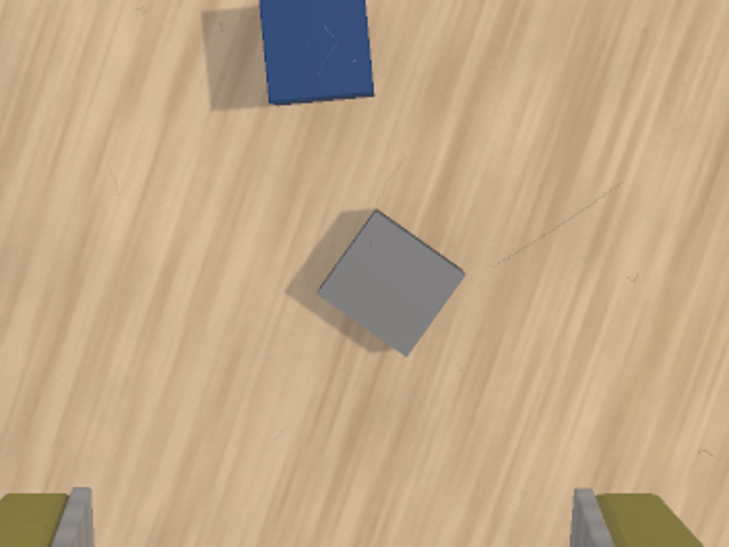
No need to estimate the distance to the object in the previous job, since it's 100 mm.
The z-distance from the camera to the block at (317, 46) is 381 mm.
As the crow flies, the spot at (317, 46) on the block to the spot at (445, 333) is 109 mm.
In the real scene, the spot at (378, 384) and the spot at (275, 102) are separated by 106 mm, point to point.
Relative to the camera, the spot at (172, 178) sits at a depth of 419 mm.
